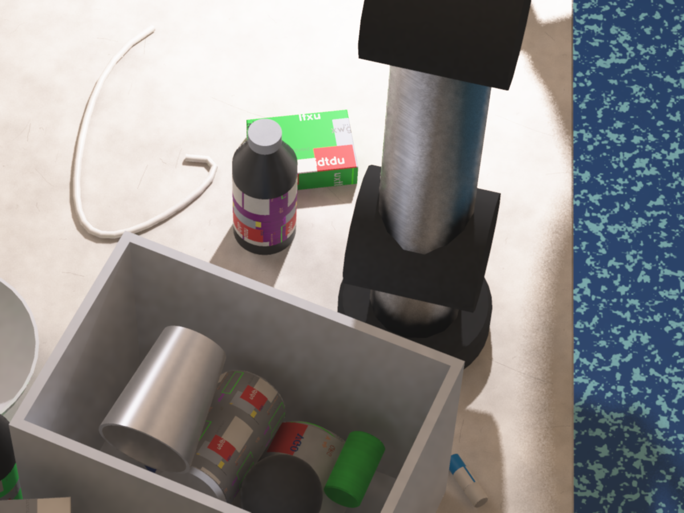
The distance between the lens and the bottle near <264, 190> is 2 m.
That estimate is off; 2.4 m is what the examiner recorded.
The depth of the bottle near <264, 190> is 2.4 m.
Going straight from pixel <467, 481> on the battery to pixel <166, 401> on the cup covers 0.4 m.
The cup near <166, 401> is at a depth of 2.1 m.
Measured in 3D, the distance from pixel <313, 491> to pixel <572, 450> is 0.4 m.
